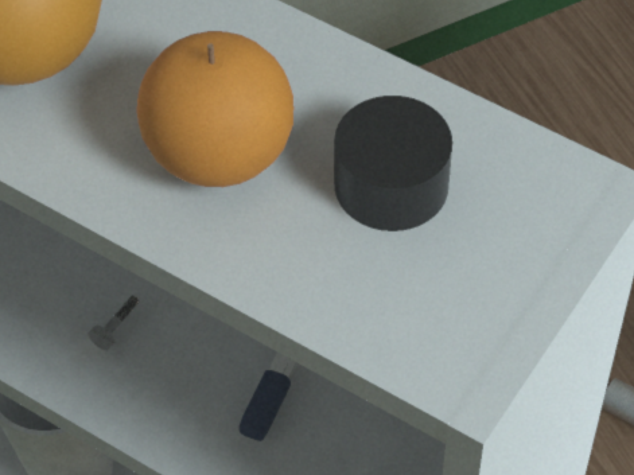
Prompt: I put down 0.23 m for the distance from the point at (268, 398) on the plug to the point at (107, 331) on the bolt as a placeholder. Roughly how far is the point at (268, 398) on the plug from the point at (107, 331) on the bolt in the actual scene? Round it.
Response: ~0.1 m

